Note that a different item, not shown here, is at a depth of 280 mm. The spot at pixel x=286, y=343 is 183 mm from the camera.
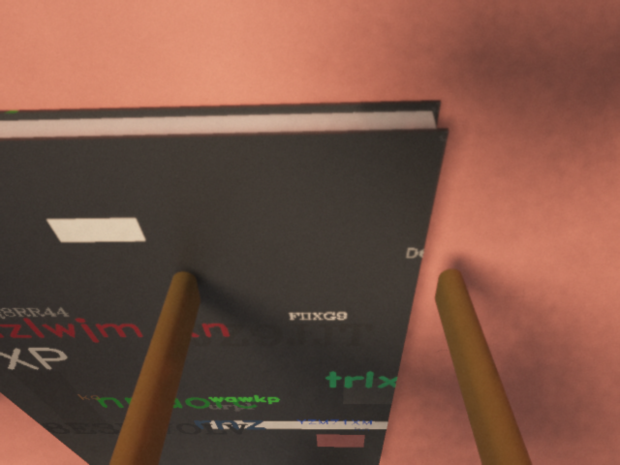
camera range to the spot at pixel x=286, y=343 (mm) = 183
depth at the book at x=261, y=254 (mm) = 143
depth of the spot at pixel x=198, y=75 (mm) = 114
